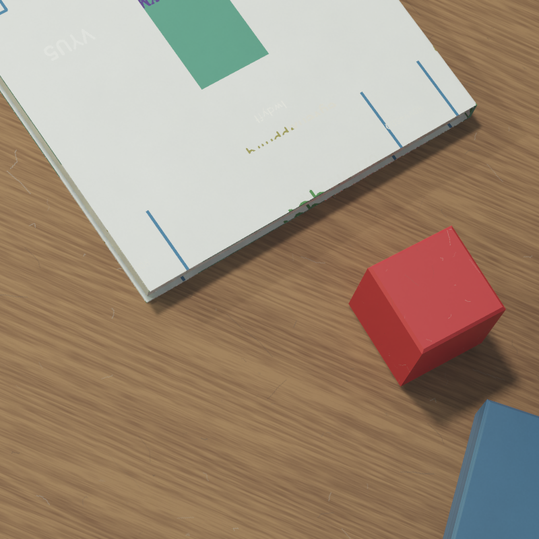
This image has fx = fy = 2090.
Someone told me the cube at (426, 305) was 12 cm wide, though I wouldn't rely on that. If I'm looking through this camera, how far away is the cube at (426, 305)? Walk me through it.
Physical size ≈ 5.3 cm
Edge pixels: (370, 339), (480, 270)
Size in the image = sqrt((480 - 370)^2 + (339 - 270)^2) = 130 px
Distance = focal length * physical size / size in the image = 2090 * 5.3 / 130 = 85.2 cm
